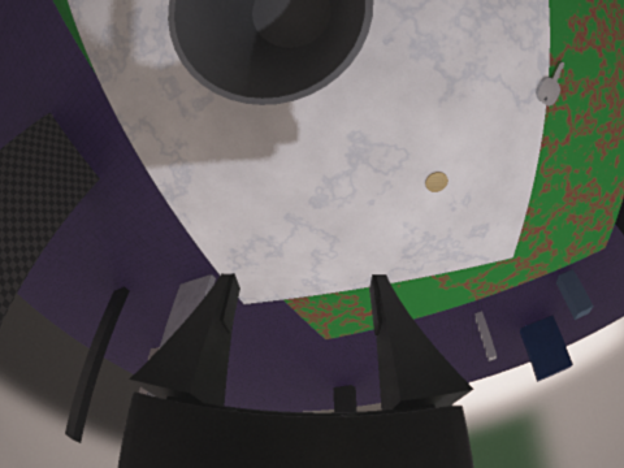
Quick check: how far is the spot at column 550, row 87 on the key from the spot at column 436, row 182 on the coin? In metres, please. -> 0.138 meters
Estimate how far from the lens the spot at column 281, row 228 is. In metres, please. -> 0.279 meters
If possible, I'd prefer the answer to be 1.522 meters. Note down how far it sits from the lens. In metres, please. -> 0.279 meters
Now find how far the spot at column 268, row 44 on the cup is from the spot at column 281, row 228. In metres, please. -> 0.169 meters
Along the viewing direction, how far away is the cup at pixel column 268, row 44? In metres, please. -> 0.156 meters
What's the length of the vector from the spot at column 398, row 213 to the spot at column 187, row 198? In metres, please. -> 0.202 meters
